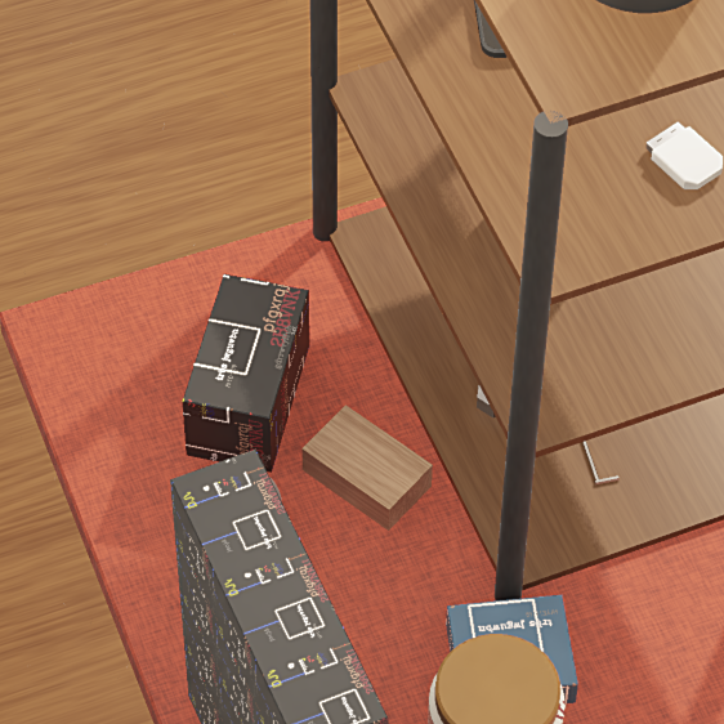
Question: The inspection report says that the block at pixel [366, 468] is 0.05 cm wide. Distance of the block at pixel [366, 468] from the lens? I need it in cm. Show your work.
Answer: 0.05 cm can't be right, so I'll go by the picture.
Physical size ≈ 5.5 cm
Opposite edges: (343, 499), (388, 436)
Apparent size = √((388 - 343)² + (499 - 436)²) = 77 px
Focal length ≈ 2970 px
Distance from the camera = focal length · physical size / apparent size = 2970 · 5.5 / 77 = 212.1 cm
